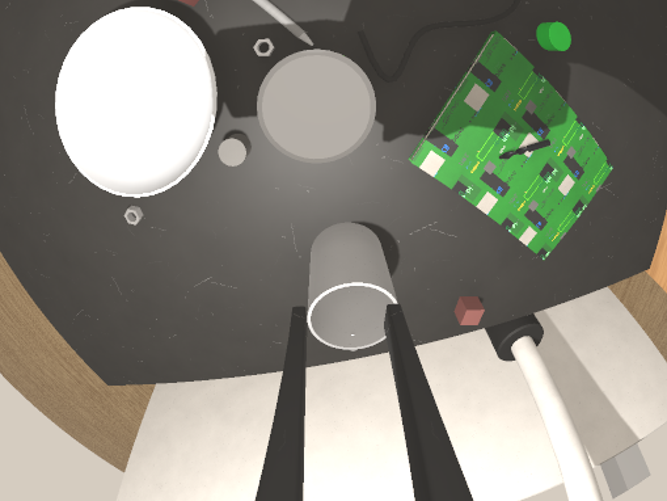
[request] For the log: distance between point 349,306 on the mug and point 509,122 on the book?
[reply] Approximately 26.3cm.
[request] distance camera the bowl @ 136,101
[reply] Approximately 25.6cm.
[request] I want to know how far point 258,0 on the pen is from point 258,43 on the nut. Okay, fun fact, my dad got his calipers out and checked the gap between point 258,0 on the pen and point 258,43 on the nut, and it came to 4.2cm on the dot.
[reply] 4.2cm.
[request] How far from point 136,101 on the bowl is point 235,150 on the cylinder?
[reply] Approximately 12.4cm.
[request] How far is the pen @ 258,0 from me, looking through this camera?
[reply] Approximately 21.2cm.
